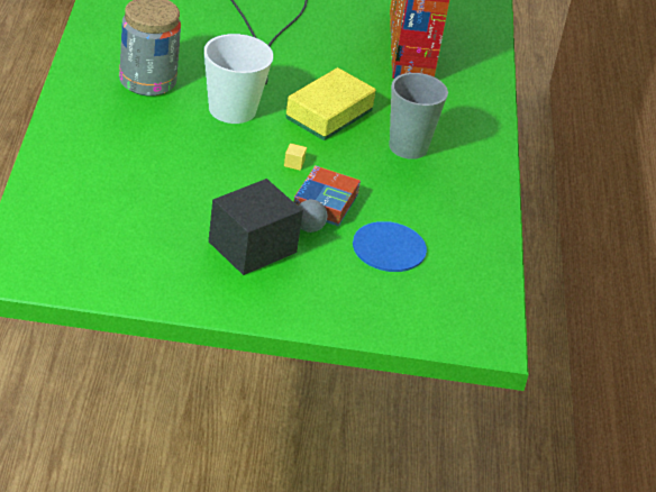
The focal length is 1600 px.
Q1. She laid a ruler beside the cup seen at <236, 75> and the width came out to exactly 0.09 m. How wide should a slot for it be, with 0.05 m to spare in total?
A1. 0.14 m

